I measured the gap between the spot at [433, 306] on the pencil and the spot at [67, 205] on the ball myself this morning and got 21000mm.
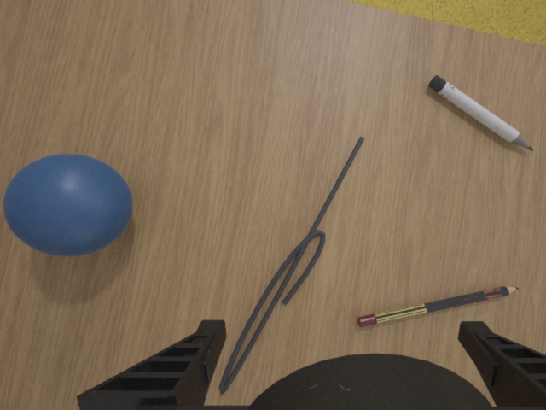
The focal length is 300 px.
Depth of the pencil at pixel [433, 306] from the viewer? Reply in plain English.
227mm or so.
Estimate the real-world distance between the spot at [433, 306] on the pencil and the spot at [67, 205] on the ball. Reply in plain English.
Roughly 256mm. The 21000mm figure must have the wrong number or unit.
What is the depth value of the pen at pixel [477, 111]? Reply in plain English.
Approximately 234mm.
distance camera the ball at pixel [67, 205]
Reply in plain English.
About 180mm from the camera.
